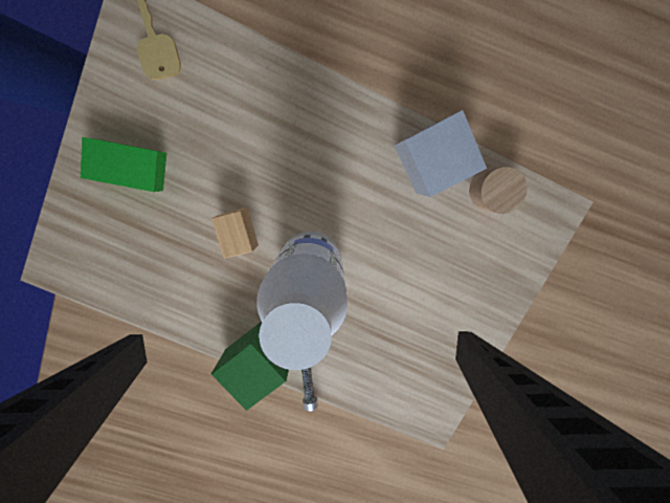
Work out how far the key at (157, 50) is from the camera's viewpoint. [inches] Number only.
9.6

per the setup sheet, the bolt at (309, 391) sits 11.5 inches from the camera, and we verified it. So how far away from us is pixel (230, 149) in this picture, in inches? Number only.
10.3

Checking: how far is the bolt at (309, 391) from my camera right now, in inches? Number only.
11.5

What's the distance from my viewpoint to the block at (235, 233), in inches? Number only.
9.9

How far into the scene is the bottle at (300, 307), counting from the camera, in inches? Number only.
5.8

